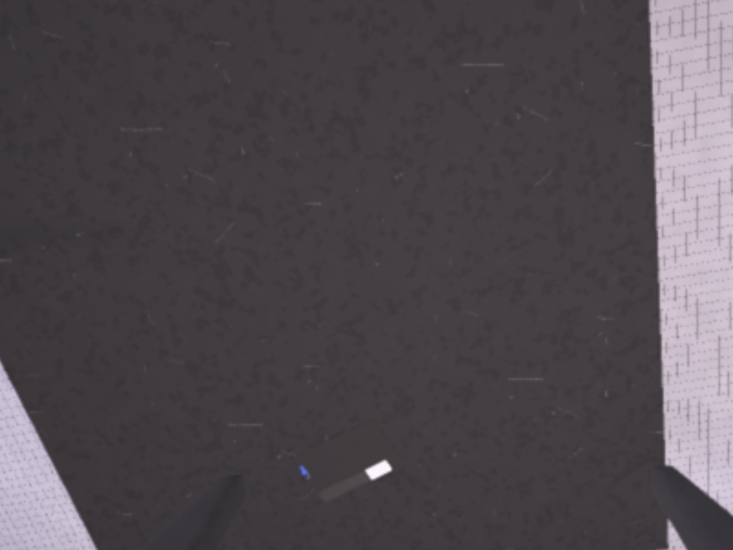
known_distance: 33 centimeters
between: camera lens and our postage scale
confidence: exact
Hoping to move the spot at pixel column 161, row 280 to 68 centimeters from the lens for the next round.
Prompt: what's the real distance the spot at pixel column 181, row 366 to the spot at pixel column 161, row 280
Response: About 7 centimeters.

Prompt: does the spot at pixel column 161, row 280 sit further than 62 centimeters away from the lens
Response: Nope.

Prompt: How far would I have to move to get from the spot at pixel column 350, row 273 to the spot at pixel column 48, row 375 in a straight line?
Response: About 27 centimeters.

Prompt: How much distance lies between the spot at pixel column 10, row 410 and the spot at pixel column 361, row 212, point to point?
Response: About 139 centimeters.

